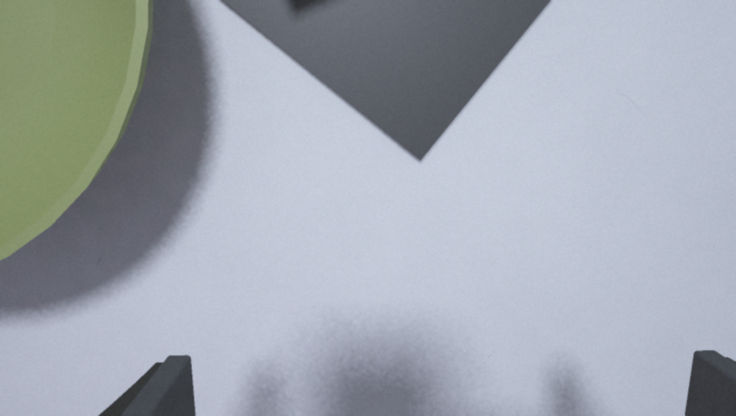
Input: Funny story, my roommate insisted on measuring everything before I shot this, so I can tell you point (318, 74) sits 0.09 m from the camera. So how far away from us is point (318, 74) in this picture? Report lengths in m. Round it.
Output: 0.09
